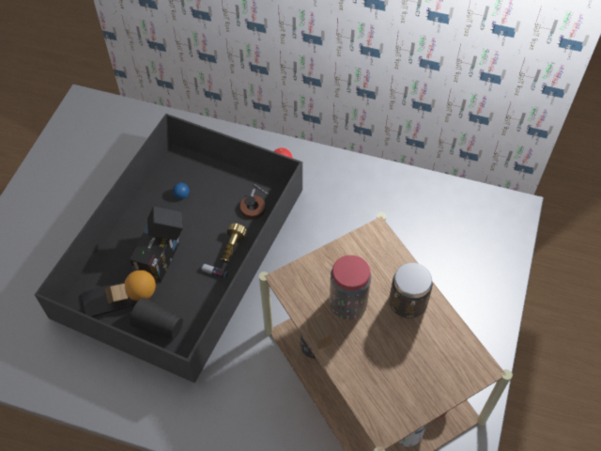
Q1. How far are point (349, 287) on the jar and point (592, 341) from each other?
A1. 1.6 meters

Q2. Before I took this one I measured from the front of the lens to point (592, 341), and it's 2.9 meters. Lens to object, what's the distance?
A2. 2.9 meters

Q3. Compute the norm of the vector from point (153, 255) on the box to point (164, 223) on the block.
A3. 0.09 meters

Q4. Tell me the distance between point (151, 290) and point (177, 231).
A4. 0.16 meters

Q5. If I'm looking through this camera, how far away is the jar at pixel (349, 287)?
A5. 1.56 meters

